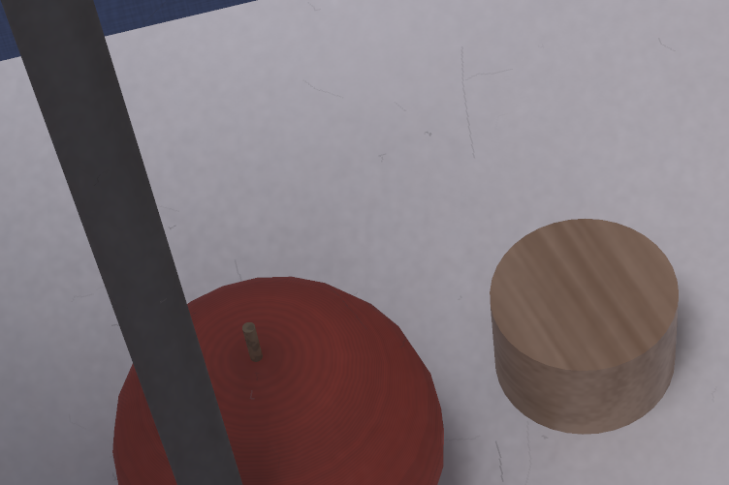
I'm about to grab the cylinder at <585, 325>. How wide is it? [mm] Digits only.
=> 40
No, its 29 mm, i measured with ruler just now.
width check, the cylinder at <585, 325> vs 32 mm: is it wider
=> No.
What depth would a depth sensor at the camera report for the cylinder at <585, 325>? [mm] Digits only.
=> 307
